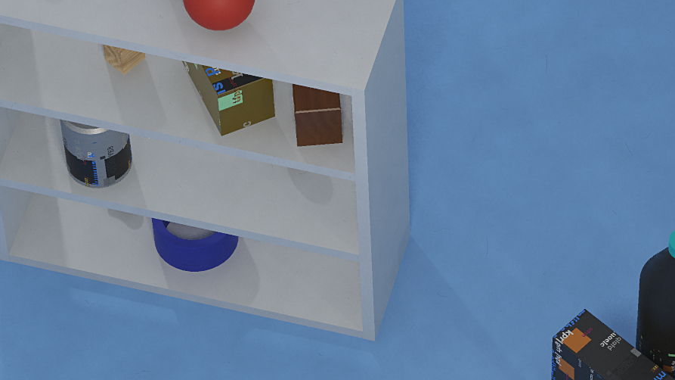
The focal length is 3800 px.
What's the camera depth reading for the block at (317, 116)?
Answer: It's about 4.08 m away.
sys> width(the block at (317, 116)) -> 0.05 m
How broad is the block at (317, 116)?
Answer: 0.05 m
